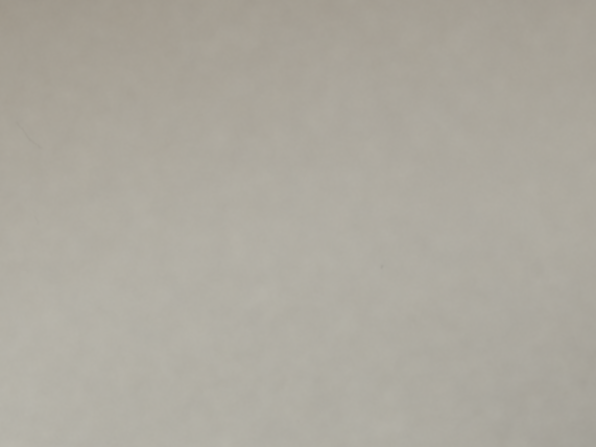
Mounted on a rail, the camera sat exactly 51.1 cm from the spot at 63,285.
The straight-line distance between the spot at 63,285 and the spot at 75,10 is 12.2 cm.
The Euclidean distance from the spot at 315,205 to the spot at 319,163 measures 1.8 cm.
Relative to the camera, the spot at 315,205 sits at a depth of 51.9 cm.
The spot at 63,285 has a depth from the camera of 51.1 cm.
